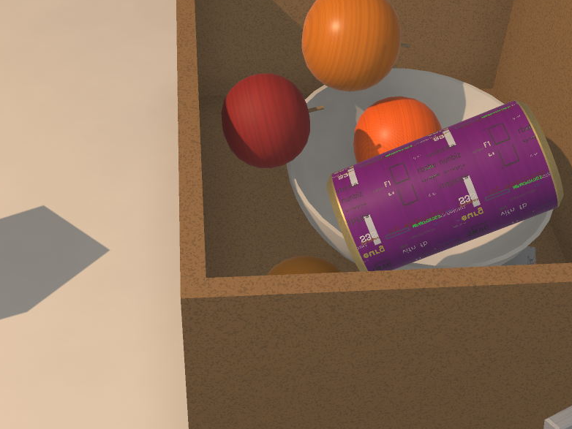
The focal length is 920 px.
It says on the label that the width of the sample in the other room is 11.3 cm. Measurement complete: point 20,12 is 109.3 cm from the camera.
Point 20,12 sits 109.3 cm from the camera.
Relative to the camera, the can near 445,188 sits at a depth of 59.3 cm.
